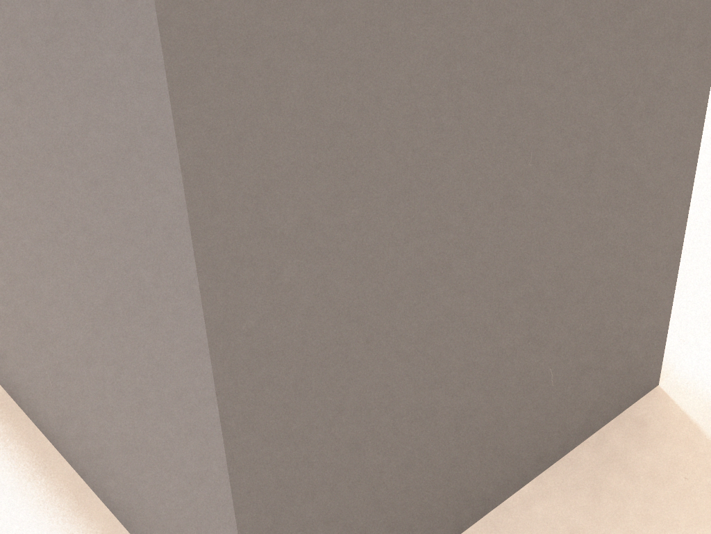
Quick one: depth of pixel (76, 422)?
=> roughly 0.357 metres
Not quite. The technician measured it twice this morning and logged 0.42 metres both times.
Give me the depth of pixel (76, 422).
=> 0.42 metres
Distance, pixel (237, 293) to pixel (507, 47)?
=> roughly 0.111 metres
